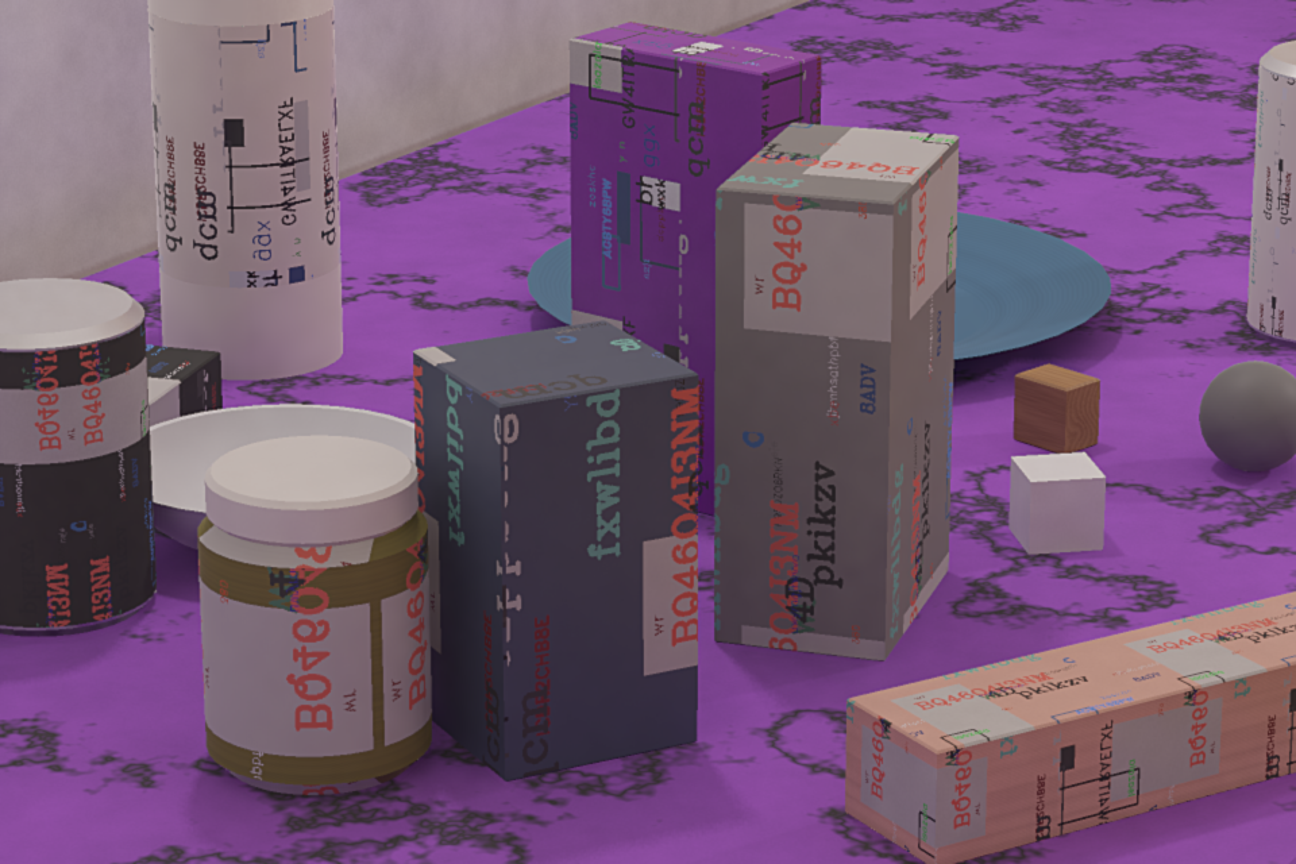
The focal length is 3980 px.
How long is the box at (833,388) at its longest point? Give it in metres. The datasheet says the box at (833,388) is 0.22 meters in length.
I'll go with the given 0.22 meters.
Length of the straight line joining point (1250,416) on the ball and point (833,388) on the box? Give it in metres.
It comes to 0.3 meters.
